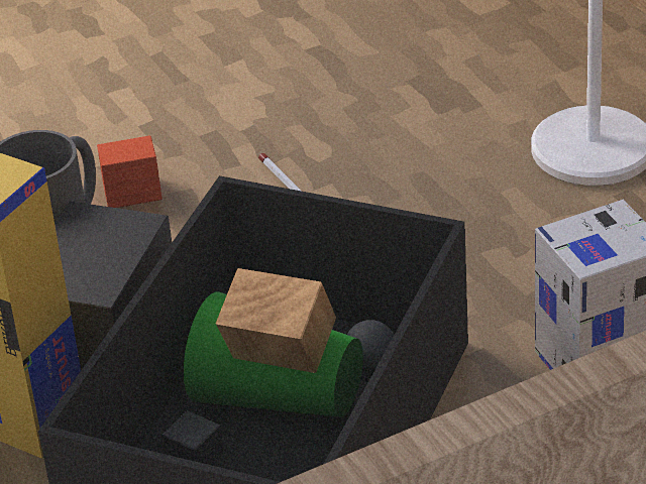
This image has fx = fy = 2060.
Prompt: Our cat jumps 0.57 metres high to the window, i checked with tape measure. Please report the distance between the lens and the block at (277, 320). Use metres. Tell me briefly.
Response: The camera is separated from the block at (277, 320) by 1.46 metres.

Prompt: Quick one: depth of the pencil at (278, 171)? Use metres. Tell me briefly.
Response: The z-distance from the camera to the pencil at (278, 171) is 1.79 metres.

